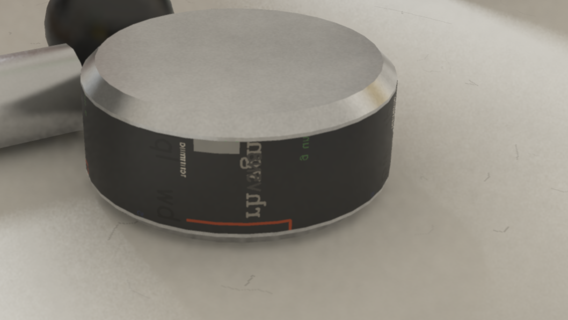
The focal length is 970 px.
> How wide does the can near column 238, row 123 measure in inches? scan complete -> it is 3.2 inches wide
3.2
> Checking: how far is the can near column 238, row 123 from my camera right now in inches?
9
